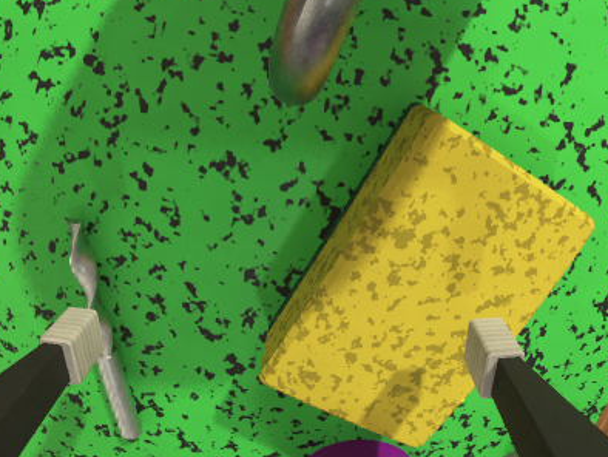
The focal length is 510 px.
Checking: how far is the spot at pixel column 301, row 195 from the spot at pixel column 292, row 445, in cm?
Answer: My estimate is 10.6 centimetres.
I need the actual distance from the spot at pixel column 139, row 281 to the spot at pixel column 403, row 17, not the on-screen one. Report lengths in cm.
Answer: My estimate is 12.4 centimetres.
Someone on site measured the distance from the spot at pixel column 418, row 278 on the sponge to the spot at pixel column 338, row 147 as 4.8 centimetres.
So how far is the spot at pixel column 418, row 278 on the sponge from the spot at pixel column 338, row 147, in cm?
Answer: It comes to 4.8 centimetres.
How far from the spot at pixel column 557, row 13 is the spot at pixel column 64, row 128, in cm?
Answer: It comes to 16.5 centimetres.
